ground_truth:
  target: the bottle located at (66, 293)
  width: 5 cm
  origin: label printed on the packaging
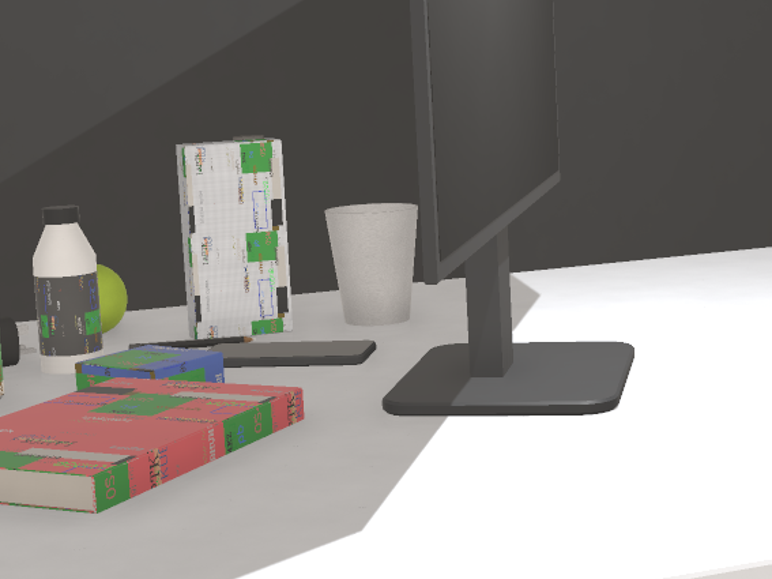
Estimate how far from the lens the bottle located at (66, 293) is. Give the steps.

True span: about 5.0 cm, as given
Endpoints: (36, 291), (97, 287)
Span in the image = sqrt((97 - 36)^2 + (291 - 287)^2) = 61 px
Focal length: about 1610 px
Depth = focal length * true span / span in the image = 1610 * 5.0 / 61 = 132.0 cm
